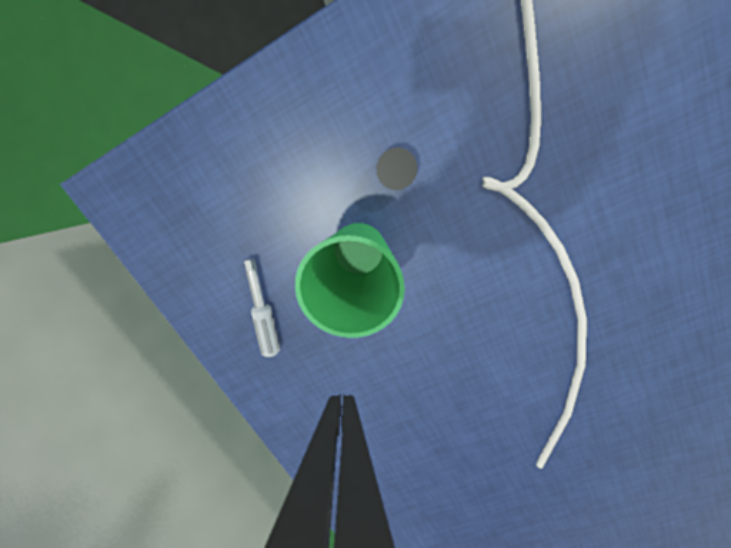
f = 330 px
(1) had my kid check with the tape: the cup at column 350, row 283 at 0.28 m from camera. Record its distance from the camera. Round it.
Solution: The camera is separated from the cup at column 350, row 283 by 0.28 m.
